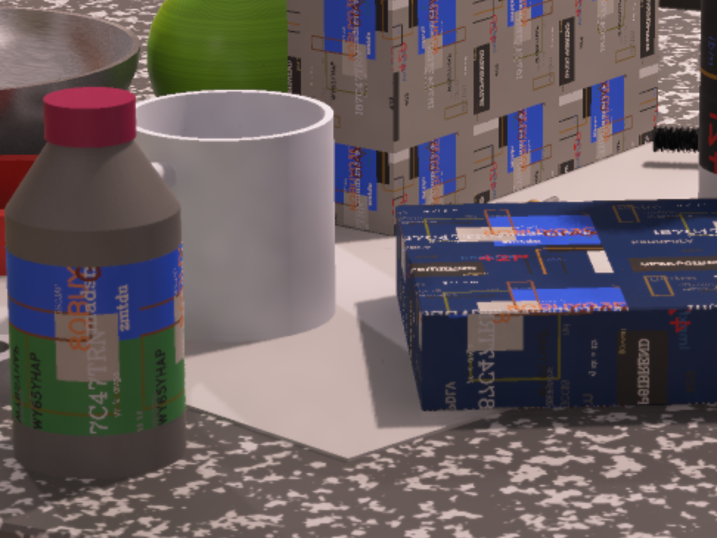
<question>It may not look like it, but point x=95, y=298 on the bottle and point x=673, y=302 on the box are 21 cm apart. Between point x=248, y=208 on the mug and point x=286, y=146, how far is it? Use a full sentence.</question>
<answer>The direct distance between point x=248, y=208 on the mug and point x=286, y=146 works out to 3 cm.</answer>
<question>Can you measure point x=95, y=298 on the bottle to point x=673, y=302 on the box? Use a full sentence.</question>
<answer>Between point x=95, y=298 on the bottle and point x=673, y=302 on the box, the distance is 21 cm.</answer>
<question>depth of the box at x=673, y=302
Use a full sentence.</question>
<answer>Measured from the camera, the box at x=673, y=302 is 130 cm away.</answer>
